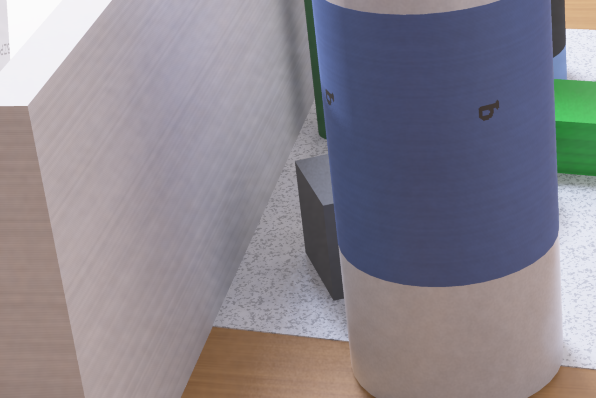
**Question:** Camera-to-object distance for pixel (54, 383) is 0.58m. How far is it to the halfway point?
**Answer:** That would be 0.29m.

